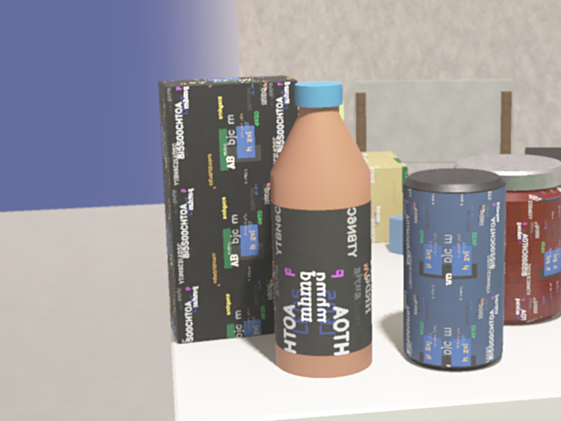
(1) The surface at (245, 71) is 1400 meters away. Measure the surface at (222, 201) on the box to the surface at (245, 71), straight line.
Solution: 5.462 meters
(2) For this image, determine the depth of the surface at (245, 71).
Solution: It looks closer to 6.133 meters, so I'd double-check that 1400 meters.
